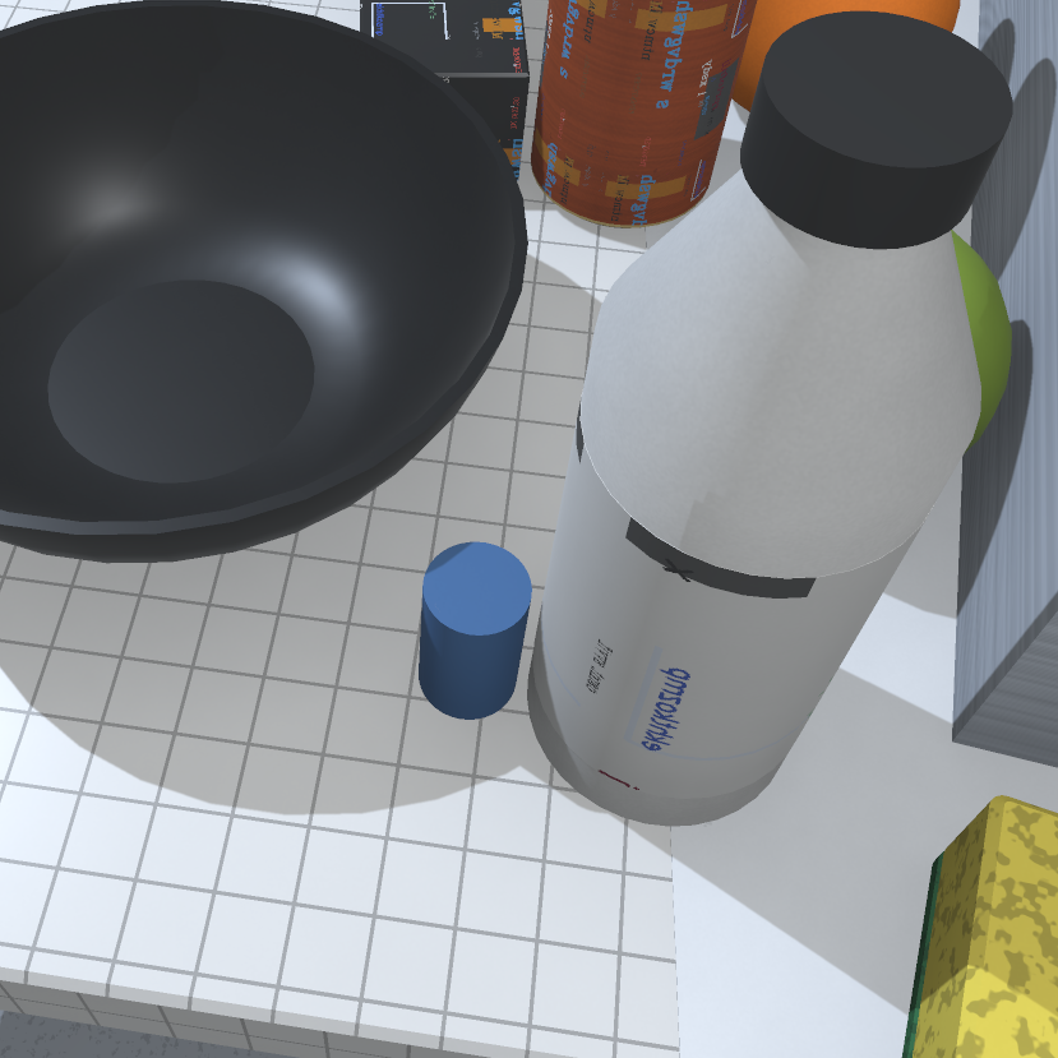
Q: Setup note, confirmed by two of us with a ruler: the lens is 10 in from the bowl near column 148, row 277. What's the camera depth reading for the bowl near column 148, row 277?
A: 10 in
